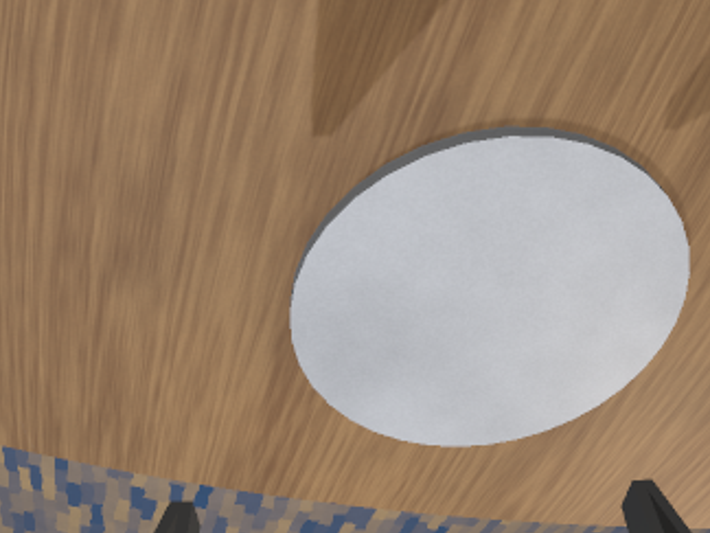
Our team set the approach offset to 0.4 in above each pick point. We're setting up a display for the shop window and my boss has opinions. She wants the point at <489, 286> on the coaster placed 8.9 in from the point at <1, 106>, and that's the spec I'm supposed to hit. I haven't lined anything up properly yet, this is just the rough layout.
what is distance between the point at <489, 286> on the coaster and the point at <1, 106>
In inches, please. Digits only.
4.2
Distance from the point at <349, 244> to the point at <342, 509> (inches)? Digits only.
67.1
